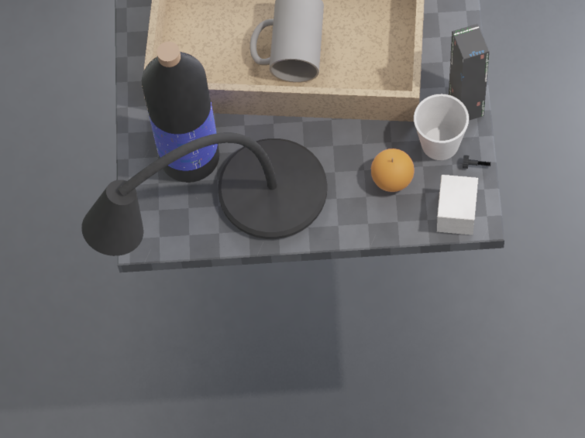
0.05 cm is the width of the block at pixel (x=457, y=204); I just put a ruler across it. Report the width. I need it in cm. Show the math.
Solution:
0.05 cm can't be right, so I'll go by the picture.
Depth ≈ 282.9 cm
Edge pixels: (438, 203), (475, 206)
Size in pixels = √((475 − 438)² + (206 − 203)²) = 37 px
Focal length ≈ 2010 px
True size = depth × size in pixels / focal length = 282.9 × 37 / 2010 = 5.2 cm
